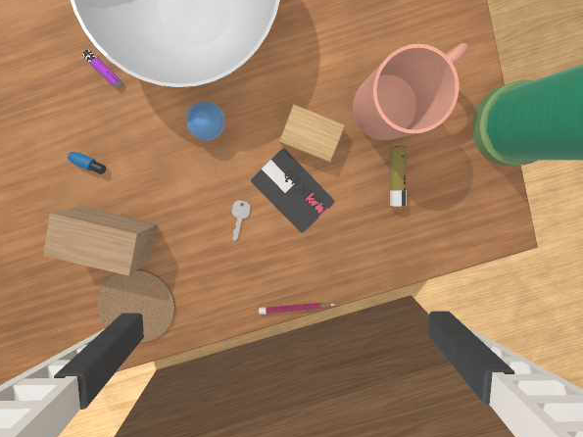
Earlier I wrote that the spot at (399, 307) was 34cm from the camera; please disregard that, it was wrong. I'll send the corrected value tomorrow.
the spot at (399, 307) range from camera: 111.3cm
